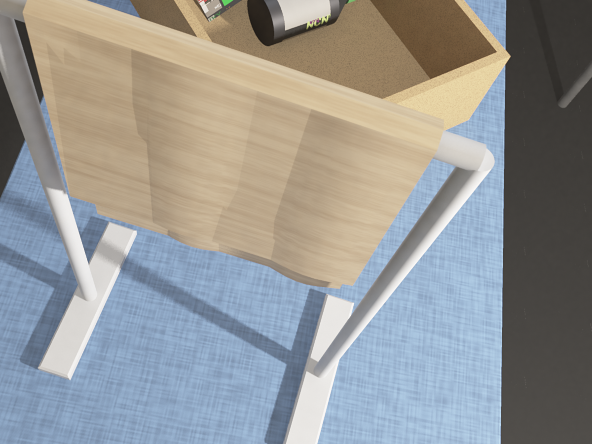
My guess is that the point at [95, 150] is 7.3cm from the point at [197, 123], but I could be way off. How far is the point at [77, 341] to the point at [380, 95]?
Measured point to point, the point at [77, 341] and the point at [380, 95] are 45.3cm apart.

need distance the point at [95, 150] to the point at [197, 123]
A straight line from the point at [95, 150] to the point at [197, 123] would be 8.2cm long.

